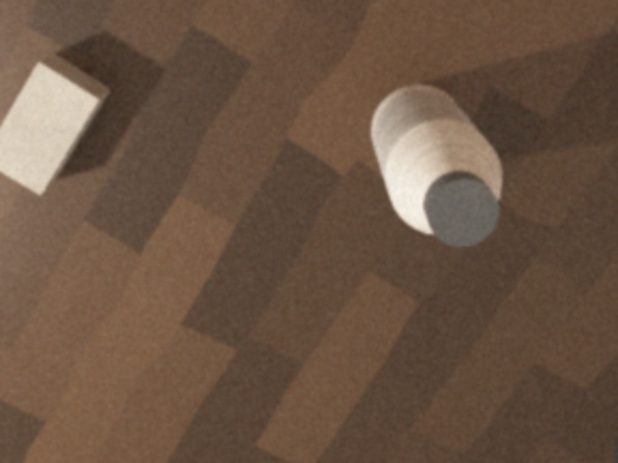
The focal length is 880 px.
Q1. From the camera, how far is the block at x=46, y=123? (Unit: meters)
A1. 0.477

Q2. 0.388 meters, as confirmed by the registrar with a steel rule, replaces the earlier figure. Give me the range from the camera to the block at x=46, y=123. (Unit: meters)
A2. 0.388

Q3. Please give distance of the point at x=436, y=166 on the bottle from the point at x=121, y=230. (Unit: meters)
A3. 0.182

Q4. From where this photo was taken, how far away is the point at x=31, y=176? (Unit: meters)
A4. 0.396

